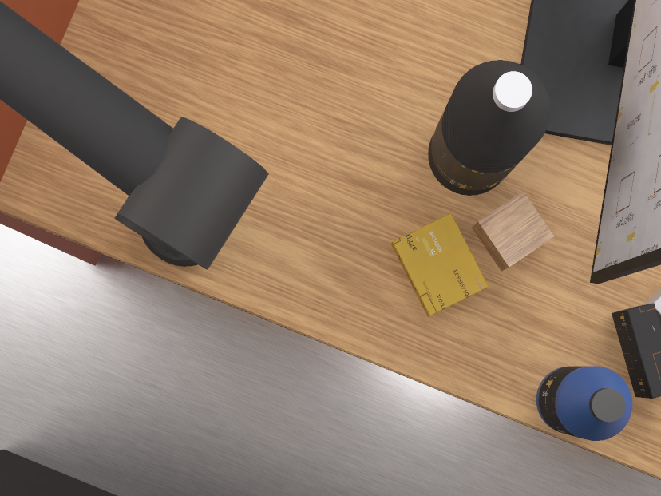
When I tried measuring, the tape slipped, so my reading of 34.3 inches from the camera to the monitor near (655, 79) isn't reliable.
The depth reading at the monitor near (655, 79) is 41.2 inches.
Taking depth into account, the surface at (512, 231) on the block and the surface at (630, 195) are 8.5 inches apart.
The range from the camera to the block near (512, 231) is 49.9 inches.
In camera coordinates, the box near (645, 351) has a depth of 48.9 inches.
